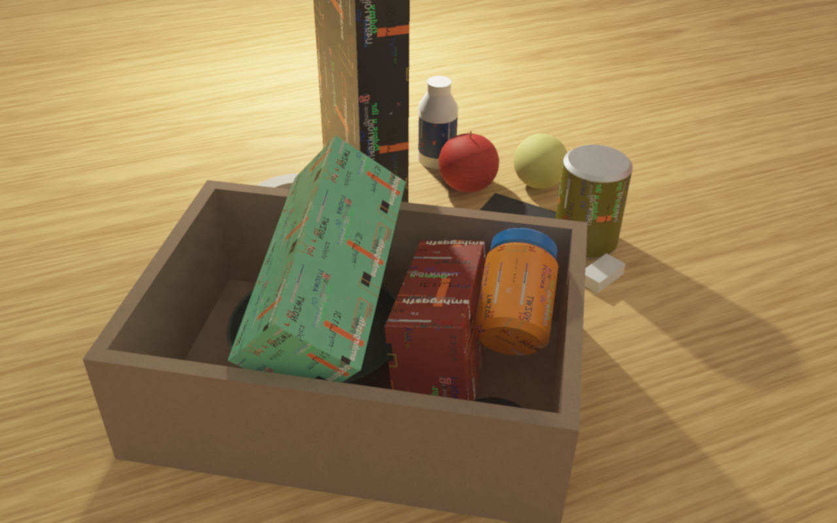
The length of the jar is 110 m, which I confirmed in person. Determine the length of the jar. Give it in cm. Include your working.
110 m can't be right, so I'll go by the picture.
Distance from the camera ≈ 73.7 cm
Endpoints: (509, 353), (524, 228)
Span in the image = √((524 - 509)² + (353 - 228)²) = 126 px
Focal length ≈ 850 px
Physical span = distance from the camera × span in the image / focal length = 73.7 × 126 / 850 = 10.9 cm
